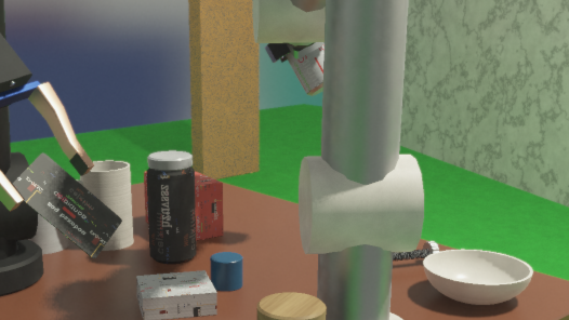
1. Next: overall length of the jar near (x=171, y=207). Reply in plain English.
The span of the jar near (x=171, y=207) along its longest direction is 0.143 metres.
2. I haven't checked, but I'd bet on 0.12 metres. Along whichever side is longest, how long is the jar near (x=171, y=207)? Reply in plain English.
The true length of the jar near (x=171, y=207), not its pixel size, is 0.143 metres.
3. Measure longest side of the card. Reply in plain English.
The overall length of the card works out to 0.084 metres.
